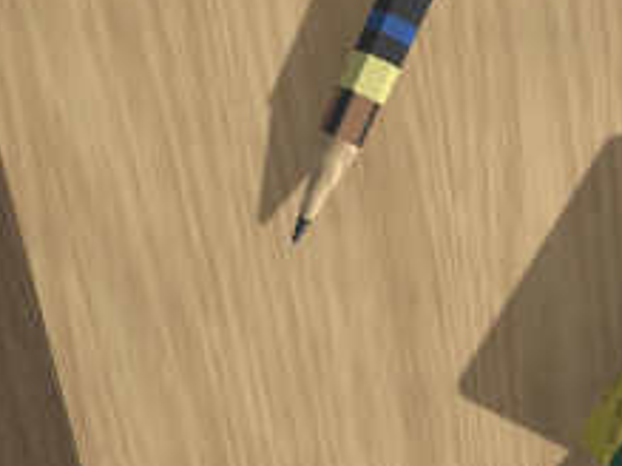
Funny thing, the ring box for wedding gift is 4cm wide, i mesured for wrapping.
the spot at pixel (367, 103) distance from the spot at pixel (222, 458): 9cm
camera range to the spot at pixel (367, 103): 20cm
